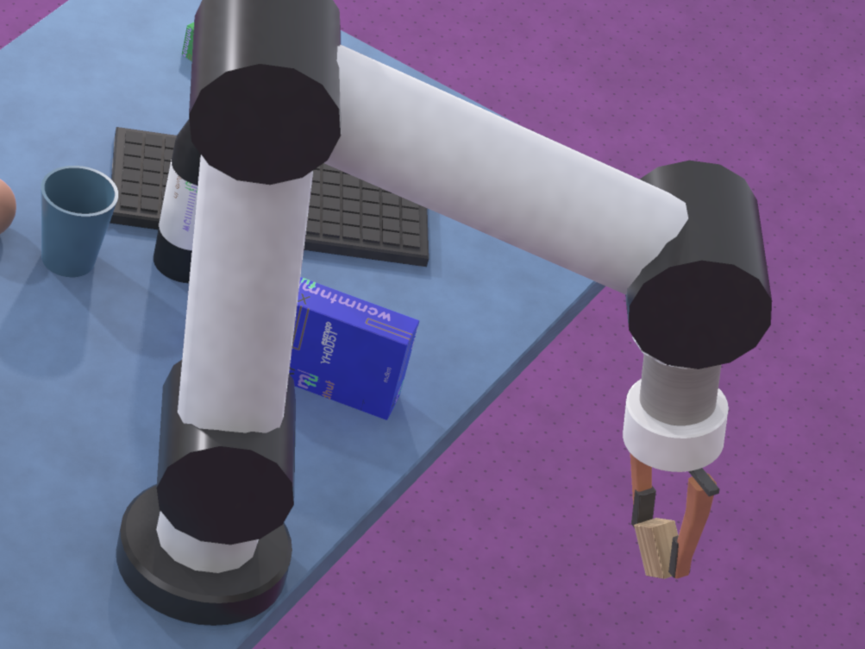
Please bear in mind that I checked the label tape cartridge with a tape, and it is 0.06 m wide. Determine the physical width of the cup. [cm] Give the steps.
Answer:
Depth ~ 290.2 cm
Endpoints: (41, 221), (109, 221)
Size in pixels = 109 - 41 = 68 px
Focal length ~ 3250 px
Real size = depth * size in pixels / focal length = 290.2 * 68 / 3250 = 6.1 cm
